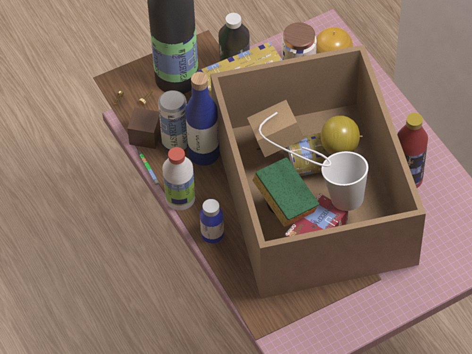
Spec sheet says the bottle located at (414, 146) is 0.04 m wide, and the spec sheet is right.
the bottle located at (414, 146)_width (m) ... 0.04
